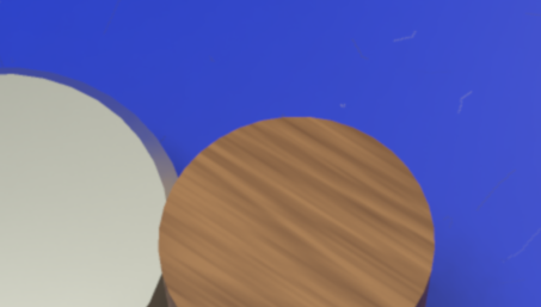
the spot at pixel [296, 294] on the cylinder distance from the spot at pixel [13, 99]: 99 millimetres
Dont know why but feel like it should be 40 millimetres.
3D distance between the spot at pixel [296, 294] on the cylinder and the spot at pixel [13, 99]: 99 millimetres
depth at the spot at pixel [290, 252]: 313 millimetres
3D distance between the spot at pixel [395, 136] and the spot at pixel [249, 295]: 112 millimetres
